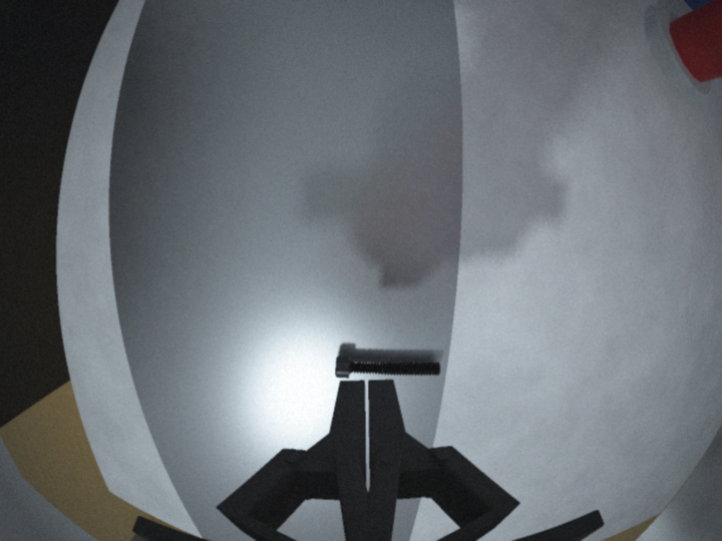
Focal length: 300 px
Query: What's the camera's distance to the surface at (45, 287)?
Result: ~298 millimetres.
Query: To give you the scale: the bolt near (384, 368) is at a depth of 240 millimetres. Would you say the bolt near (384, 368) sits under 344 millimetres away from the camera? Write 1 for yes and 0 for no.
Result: 1
